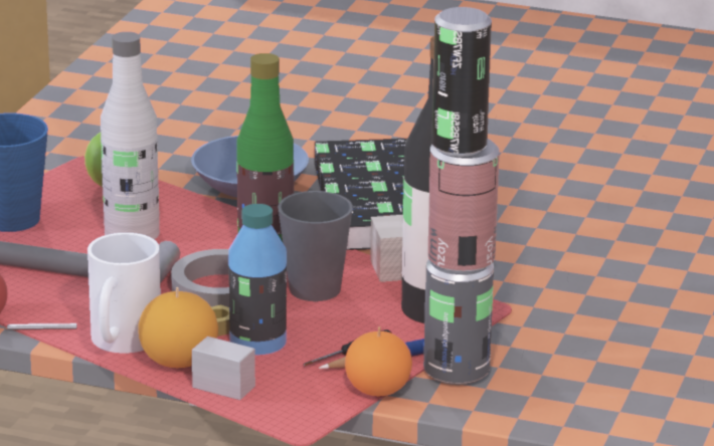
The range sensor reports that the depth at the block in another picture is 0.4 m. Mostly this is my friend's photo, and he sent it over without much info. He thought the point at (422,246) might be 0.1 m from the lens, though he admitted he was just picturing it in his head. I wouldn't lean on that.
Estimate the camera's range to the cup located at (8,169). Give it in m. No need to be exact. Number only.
2.8
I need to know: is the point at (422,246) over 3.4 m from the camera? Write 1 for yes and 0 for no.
0
